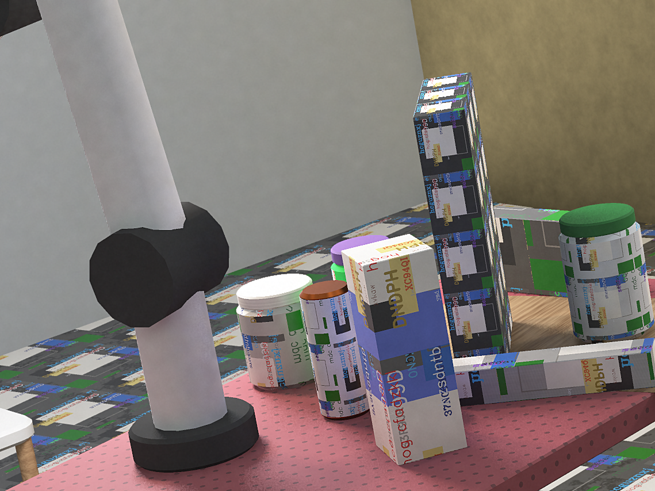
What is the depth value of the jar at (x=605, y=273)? I'd estimate 2.73 m.
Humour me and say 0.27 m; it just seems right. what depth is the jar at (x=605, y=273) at It's roughly 2.73 m from the lens.
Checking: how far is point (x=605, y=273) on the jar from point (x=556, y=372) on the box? Estimated: 0.16 m.
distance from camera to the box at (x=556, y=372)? Maybe 2.61 m.
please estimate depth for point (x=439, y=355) 2.49 m.
